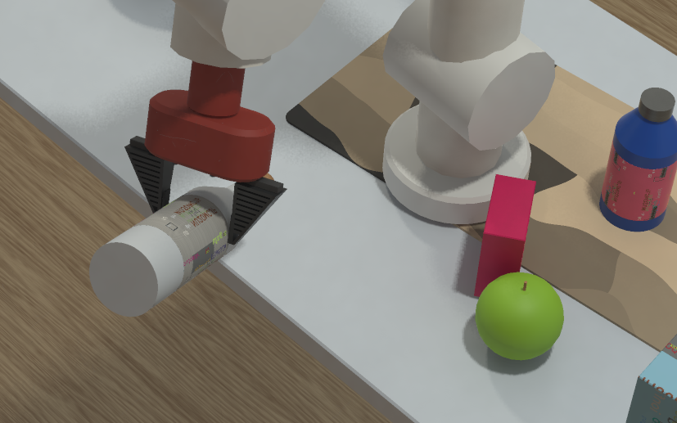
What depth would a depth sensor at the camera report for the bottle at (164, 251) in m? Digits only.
1.38
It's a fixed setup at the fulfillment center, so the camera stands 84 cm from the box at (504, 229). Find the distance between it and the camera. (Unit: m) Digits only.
0.84
